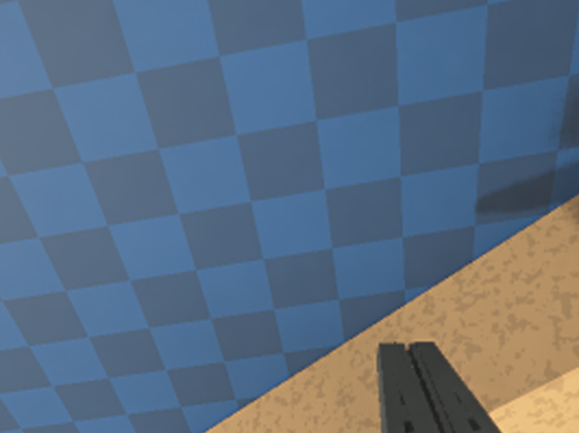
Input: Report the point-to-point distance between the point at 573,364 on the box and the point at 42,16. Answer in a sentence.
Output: From the point at 573,364 on the box to the point at 42,16 it is 14.5 centimetres.
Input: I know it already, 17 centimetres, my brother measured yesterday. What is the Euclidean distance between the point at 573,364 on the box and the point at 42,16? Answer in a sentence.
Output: Going straight from the point at 573,364 on the box to the point at 42,16 covers 17 centimetres.
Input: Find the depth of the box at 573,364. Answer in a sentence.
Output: The distance from the camera to the box at 573,364 is 14 centimetres.
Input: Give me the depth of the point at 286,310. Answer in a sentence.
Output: In camera coordinates, the point at 286,310 has a depth of 18.9 centimetres.
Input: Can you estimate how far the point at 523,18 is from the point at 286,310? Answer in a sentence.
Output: The point at 286,310 and the point at 523,18 are 12.4 centimetres apart.
